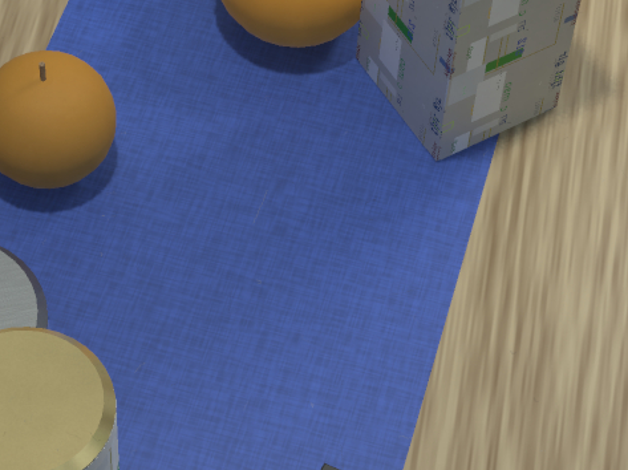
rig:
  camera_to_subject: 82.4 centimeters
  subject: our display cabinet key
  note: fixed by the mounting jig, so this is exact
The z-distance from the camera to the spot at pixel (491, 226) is 93.5 centimeters.
